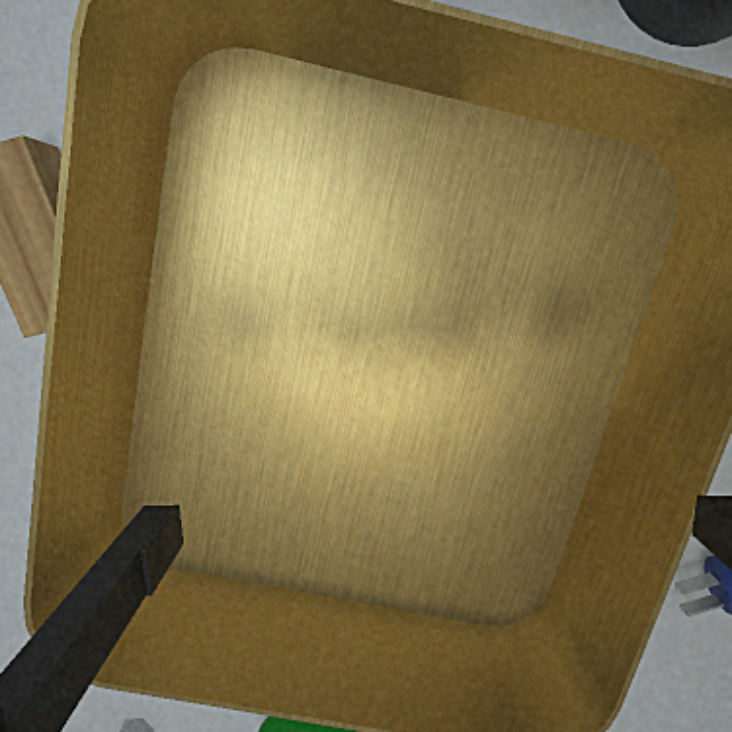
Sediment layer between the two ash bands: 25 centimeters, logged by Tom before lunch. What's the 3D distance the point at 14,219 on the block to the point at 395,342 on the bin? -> 15.3 centimeters
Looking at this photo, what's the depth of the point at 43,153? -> 17.2 centimeters
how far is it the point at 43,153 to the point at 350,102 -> 11.9 centimeters
